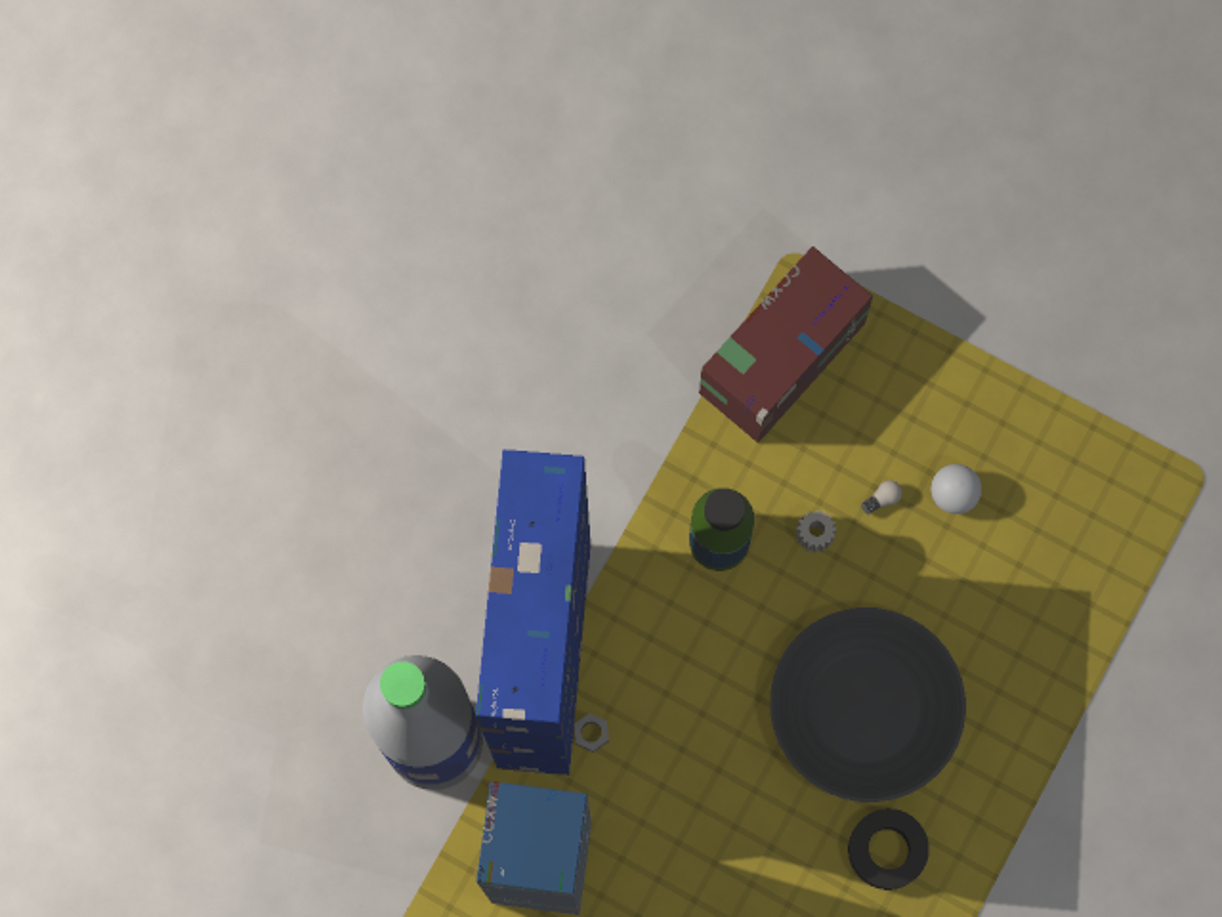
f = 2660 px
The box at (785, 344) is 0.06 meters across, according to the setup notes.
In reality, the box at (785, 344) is 0.06 meters wide.
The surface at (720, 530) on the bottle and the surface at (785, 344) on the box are 0.13 meters apart.
